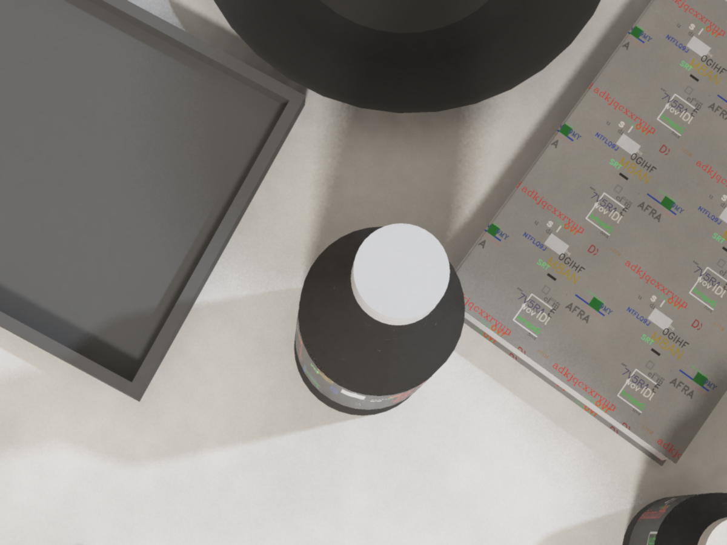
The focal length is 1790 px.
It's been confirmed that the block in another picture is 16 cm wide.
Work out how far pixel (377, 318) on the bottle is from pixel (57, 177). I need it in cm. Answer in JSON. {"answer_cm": 26.5}
